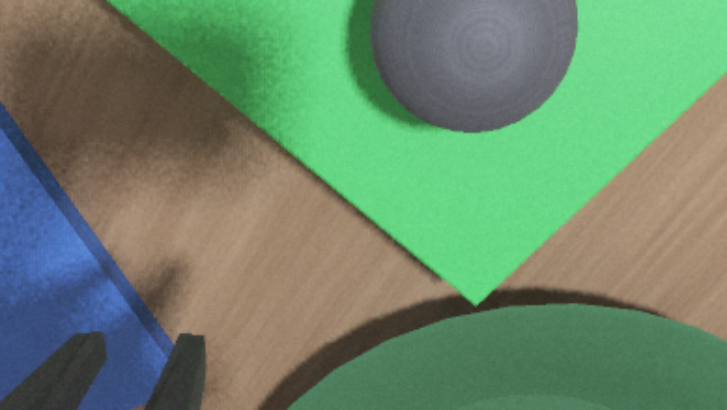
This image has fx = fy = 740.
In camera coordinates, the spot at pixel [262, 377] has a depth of 23.6 cm.
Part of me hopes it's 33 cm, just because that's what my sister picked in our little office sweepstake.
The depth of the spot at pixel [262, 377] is 23.6 cm.
